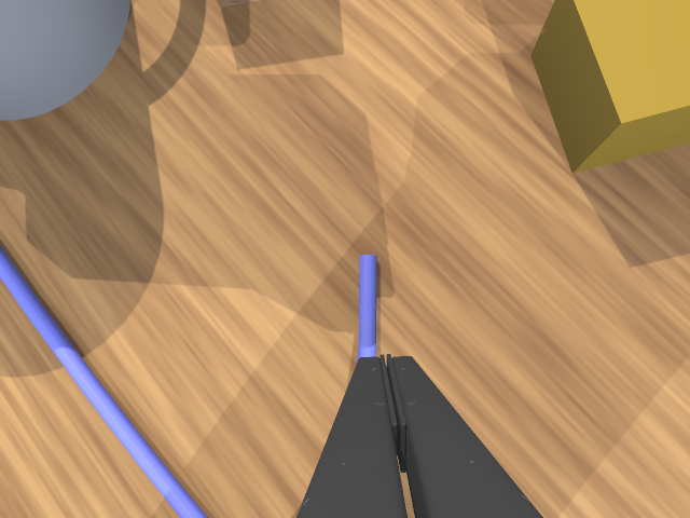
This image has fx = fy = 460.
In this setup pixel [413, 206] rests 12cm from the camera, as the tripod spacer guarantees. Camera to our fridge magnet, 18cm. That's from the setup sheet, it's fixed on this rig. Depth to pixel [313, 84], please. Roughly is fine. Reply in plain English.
It's 13cm away.
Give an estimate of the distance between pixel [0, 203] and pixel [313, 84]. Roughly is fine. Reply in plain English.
Straight line: 10cm.
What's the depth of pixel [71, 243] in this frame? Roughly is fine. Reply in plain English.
The depth is 13cm.
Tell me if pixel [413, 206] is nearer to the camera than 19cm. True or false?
True.
